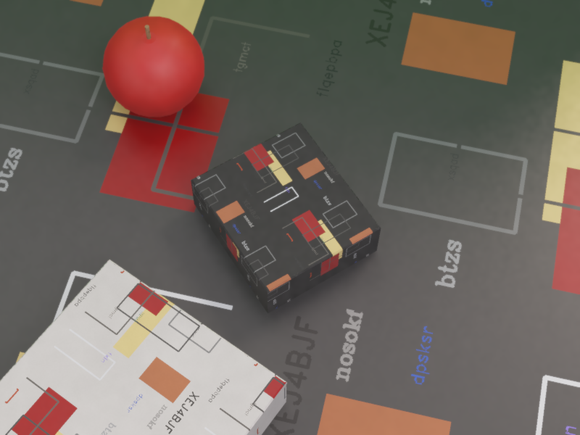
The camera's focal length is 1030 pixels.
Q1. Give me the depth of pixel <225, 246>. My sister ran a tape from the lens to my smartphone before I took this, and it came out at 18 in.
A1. 23.3 in

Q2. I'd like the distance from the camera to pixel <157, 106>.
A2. 23.9 in

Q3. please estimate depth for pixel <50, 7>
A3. 26.8 in

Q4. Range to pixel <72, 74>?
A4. 25.8 in

